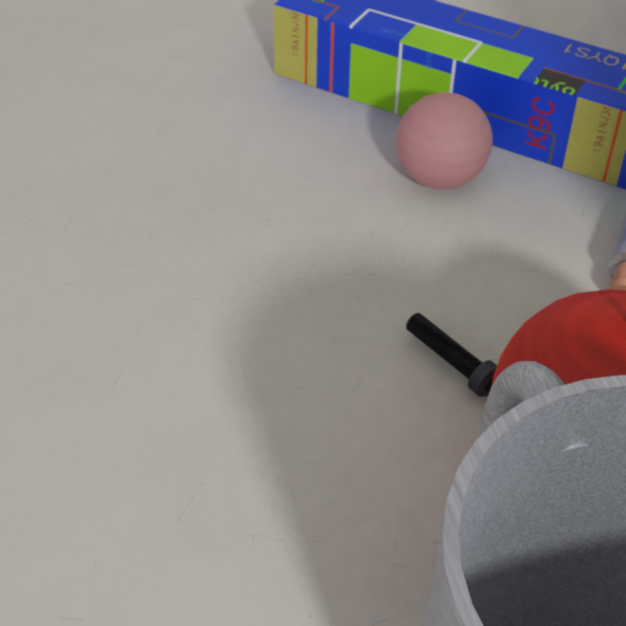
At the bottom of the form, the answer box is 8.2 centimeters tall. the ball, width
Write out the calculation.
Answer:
Depth: about 44.5 cm
Endpoints: (410, 175), (478, 106)
Size in the image = sqrt((478 - 410)^2 + (175 - 106)^2) = 97 px
Focal length: about 1090 px
Actual size = depth * size in the image / focal length = 44.5 * 97 / 1090 = 4.0 cm
